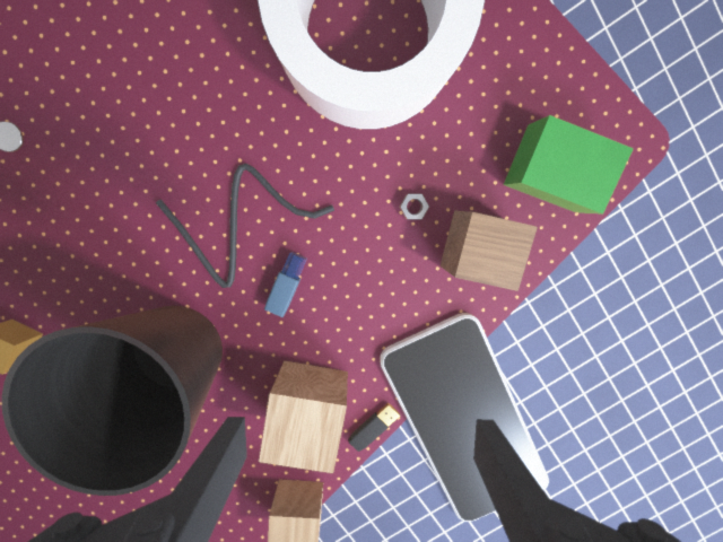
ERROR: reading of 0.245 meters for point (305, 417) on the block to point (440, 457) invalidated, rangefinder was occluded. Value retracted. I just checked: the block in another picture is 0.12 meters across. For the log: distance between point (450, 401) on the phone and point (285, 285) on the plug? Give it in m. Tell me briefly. About 0.145 meters.
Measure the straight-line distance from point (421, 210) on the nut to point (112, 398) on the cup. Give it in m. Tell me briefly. Roughly 0.233 meters in a straight line.
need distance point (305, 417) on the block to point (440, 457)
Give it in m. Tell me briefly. Somewhere around 0.117 meters.
